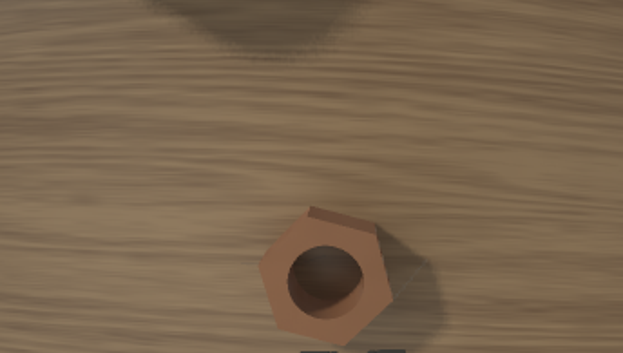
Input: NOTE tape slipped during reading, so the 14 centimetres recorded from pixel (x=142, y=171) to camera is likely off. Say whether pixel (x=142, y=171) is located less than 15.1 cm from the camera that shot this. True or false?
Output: false
